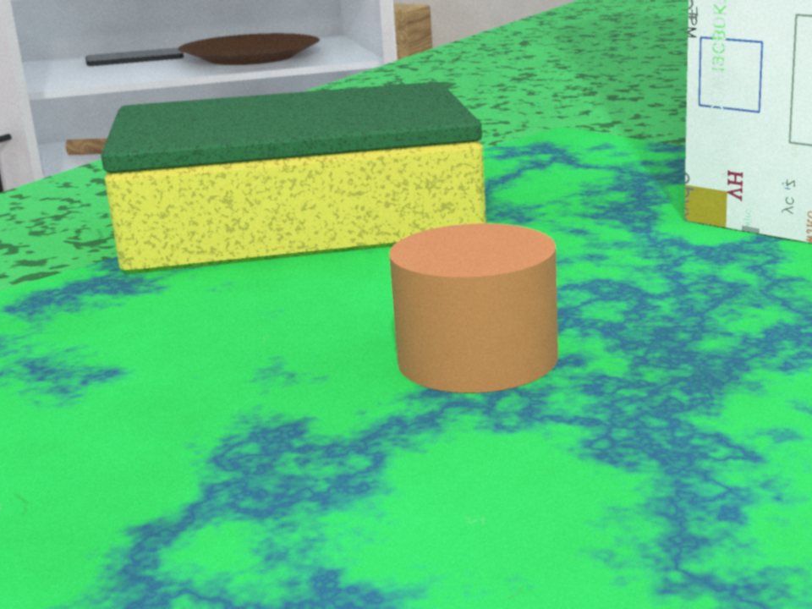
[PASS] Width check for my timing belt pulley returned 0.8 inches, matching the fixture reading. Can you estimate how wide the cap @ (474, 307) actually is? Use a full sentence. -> The width of the cap @ (474, 307) is 1.5 inches.
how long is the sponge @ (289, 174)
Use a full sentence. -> Along its longest axis, the sponge @ (289, 174) measures 4.3 inches.
